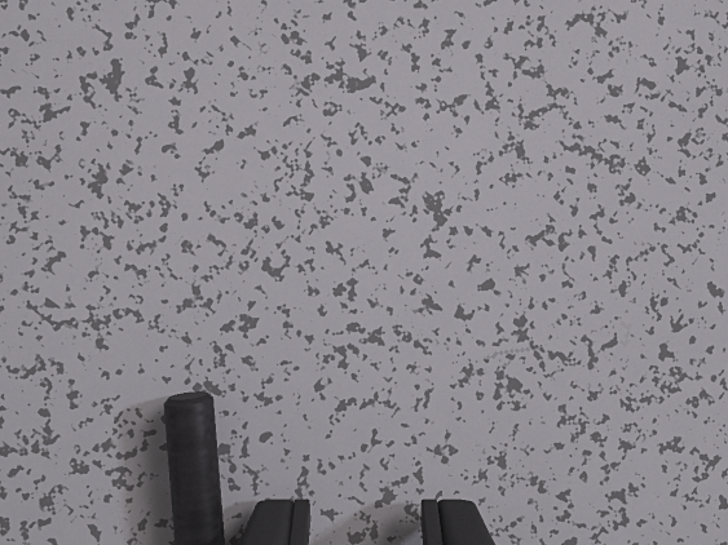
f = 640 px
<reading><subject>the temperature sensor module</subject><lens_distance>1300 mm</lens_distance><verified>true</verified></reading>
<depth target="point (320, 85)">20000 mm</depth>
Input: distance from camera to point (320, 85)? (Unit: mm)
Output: I think there's been a mix-up: it looks like 96 mm, not 20000 mm.
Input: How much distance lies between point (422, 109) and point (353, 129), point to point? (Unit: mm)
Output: 11 mm.
